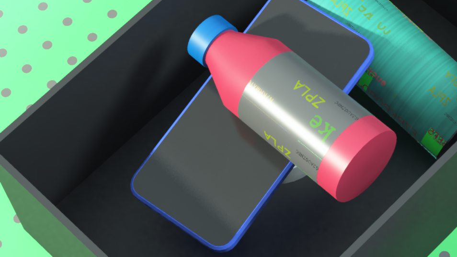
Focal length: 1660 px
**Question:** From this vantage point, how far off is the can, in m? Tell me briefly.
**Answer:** The can sits 1.023 m from the camera.

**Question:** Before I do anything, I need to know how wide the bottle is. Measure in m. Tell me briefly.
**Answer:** Edge to edge, the bottle spans 0.05 m.

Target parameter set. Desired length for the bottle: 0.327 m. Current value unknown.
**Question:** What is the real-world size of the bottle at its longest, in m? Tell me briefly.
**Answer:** The longest visible dimension of the bottle is 0.14 m.

